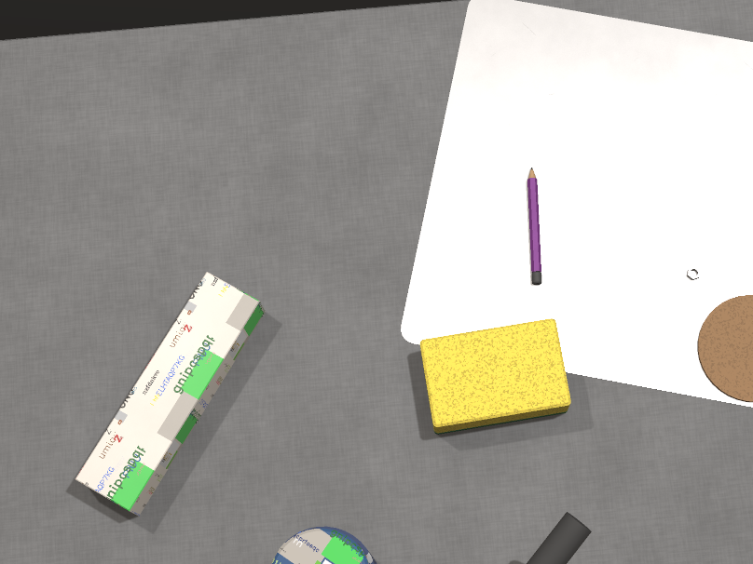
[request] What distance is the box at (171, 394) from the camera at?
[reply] 114.8 centimeters
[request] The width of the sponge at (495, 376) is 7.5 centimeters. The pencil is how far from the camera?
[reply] 121 centimeters
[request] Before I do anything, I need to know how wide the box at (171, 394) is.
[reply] 5.5 centimeters
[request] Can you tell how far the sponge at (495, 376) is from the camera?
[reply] 114.6 centimeters
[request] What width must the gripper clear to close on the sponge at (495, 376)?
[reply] 7.5 centimeters
